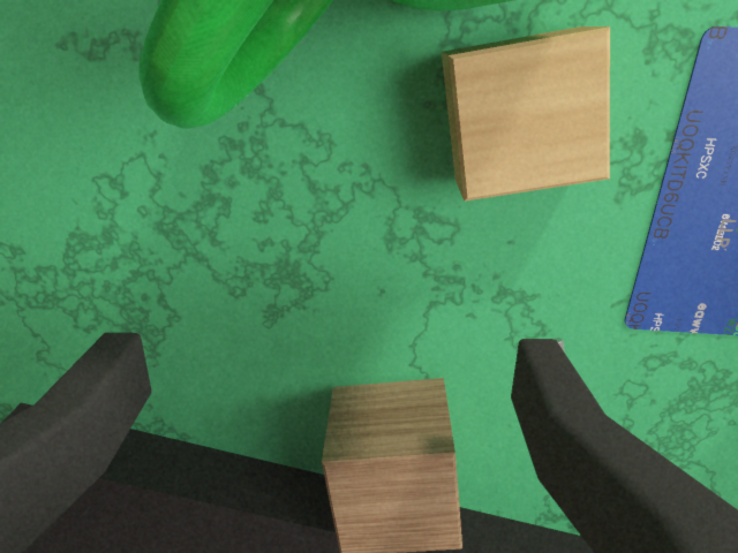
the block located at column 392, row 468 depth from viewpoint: 15.4 cm.
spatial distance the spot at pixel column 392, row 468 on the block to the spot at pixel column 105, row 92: 12.8 cm.
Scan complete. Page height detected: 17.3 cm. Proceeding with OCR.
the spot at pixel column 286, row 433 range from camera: 19.7 cm.
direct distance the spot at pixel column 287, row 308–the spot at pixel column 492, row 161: 7.8 cm.
